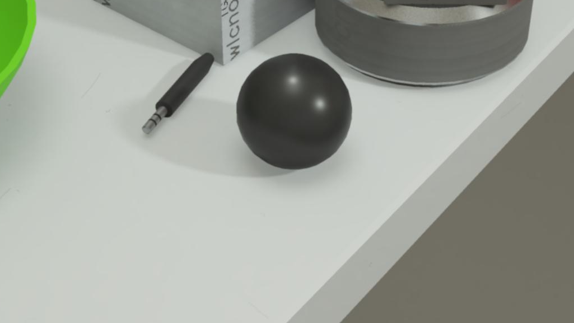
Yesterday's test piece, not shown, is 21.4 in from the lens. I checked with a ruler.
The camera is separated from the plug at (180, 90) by 18.7 in.
